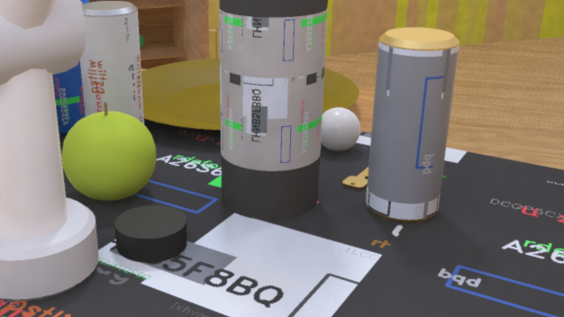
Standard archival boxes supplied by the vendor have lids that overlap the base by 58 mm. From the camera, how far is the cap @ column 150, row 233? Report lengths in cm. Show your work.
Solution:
Actual span ≈ 4.7 cm
Endpoints: (116, 235), (186, 232)
Span in pixels = √((186 − 116)² + (235 − 232)²) = 70 px
Focal length ≈ 680 px
Depth = focal length × actual span / span in pixels = 680 × 4.7 / 70 = 45.7 cm
